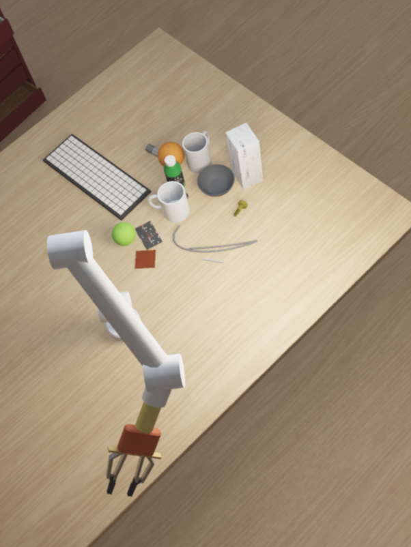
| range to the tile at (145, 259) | 2.29 m. |
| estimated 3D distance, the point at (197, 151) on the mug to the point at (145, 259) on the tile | 0.39 m. |
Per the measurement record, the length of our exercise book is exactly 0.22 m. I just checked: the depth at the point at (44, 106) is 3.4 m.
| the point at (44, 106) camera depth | 3.4 m. |
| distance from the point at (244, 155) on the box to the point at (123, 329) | 0.7 m. |
